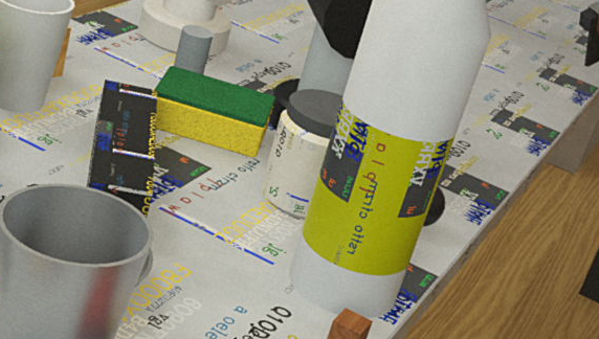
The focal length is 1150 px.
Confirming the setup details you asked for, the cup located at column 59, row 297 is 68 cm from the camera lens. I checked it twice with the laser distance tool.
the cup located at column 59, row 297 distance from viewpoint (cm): 68
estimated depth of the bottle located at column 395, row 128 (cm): 85
